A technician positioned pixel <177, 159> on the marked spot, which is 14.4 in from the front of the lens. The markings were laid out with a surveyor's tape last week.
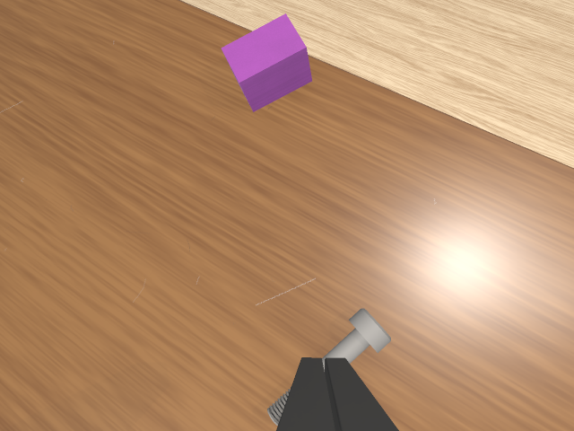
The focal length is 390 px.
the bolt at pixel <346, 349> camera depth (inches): 10.9
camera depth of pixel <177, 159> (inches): 14.4
